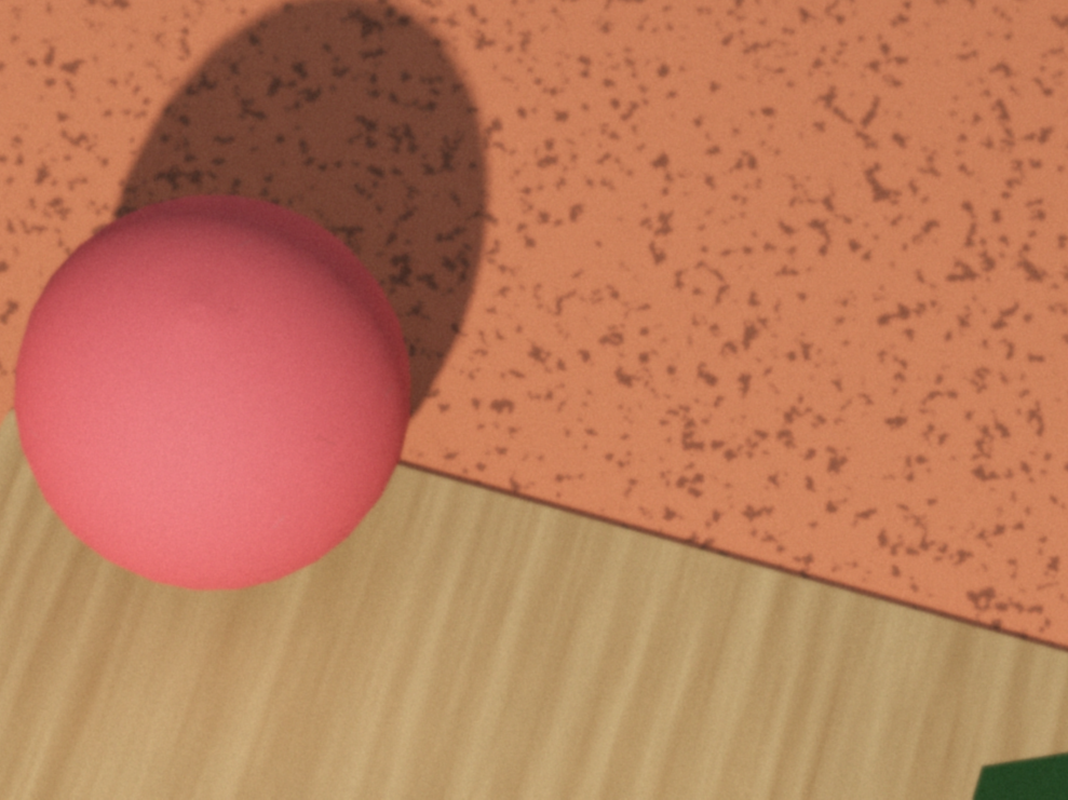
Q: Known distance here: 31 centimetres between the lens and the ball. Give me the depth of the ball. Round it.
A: The answer is 31 centimetres.
